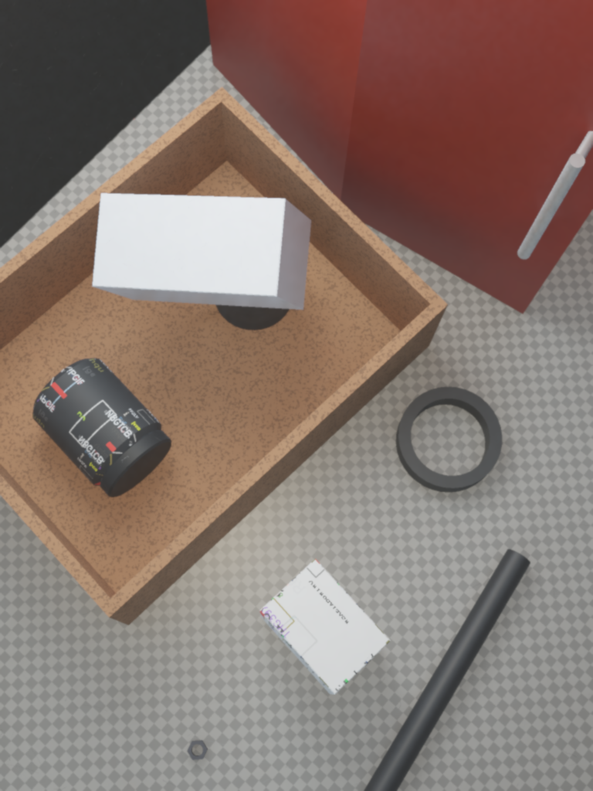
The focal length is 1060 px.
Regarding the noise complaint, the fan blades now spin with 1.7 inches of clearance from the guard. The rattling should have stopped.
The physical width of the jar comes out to 3.2 inches.
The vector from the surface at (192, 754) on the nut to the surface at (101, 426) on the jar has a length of 12 inches.
